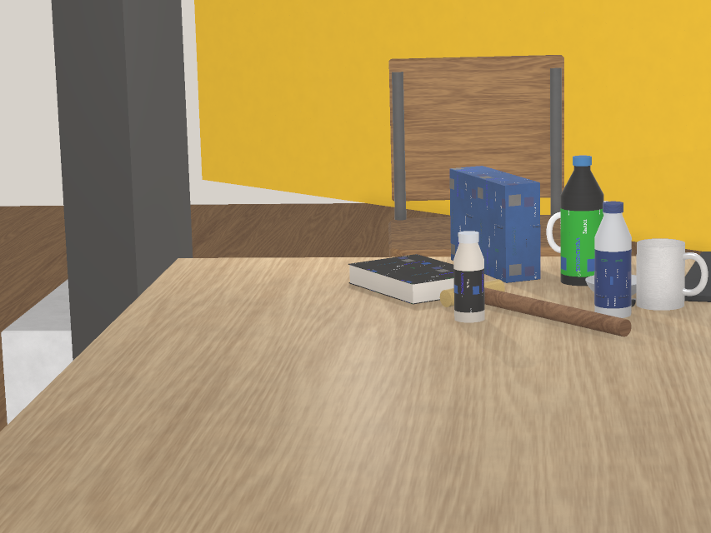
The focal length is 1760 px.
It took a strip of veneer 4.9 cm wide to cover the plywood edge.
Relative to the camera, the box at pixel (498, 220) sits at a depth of 284 cm.
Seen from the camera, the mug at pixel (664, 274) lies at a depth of 260 cm.
